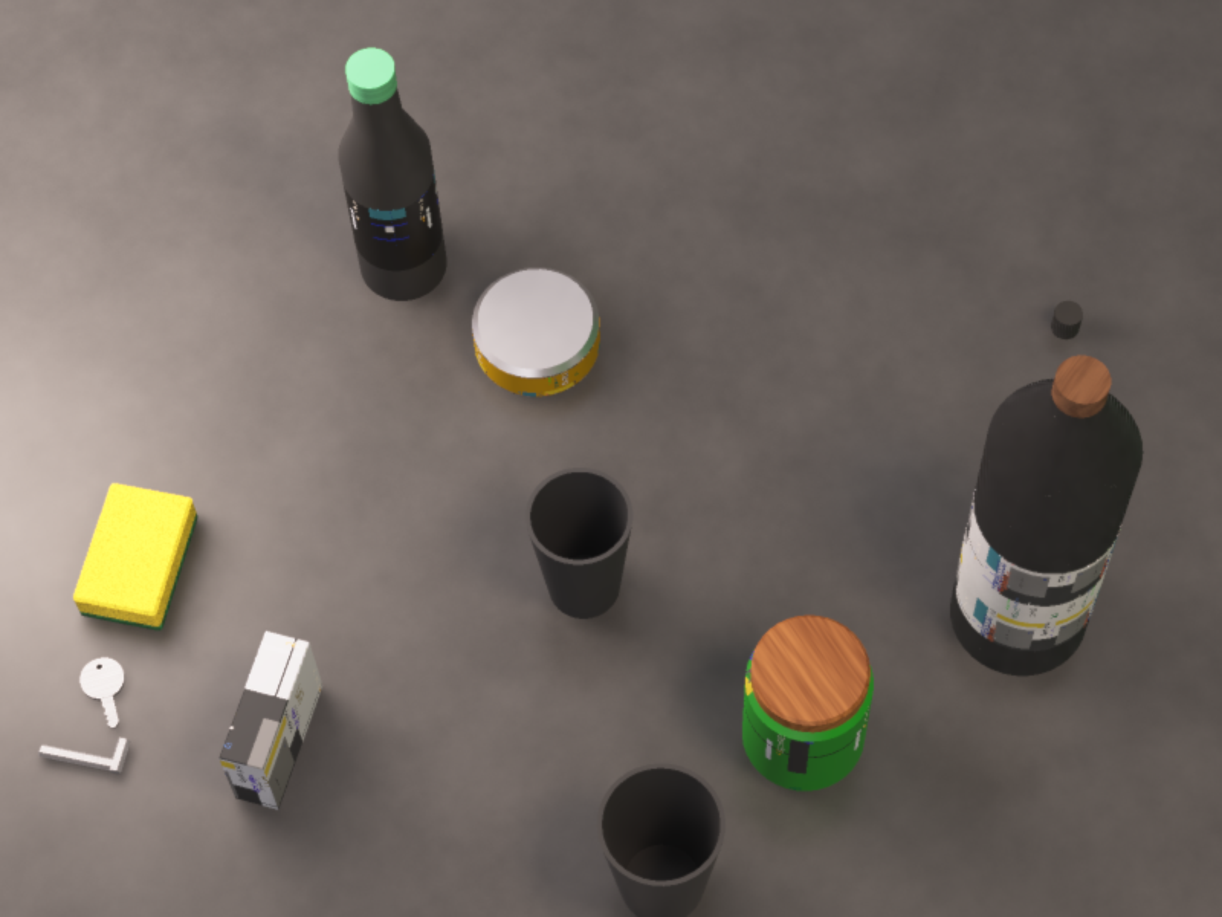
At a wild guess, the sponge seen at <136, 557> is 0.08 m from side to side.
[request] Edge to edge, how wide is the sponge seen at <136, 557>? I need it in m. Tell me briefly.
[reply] 0.06 m or so.
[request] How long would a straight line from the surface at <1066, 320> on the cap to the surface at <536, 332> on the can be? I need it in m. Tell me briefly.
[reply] 0.35 m or so.
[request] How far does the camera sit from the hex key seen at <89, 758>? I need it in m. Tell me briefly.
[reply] 1.71 m, roughly.
